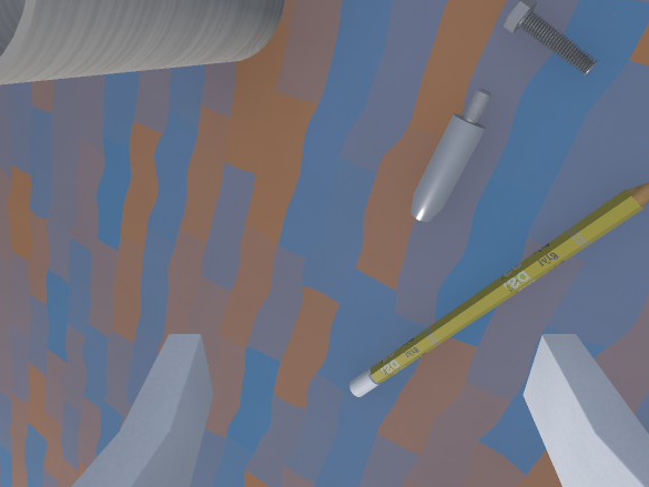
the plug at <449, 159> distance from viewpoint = 0.17 metres.
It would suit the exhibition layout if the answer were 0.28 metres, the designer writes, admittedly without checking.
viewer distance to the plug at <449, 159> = 0.17 metres.
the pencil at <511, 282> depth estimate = 0.17 metres.
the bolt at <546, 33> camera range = 0.15 metres.
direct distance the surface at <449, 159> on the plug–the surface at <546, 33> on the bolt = 0.05 metres.
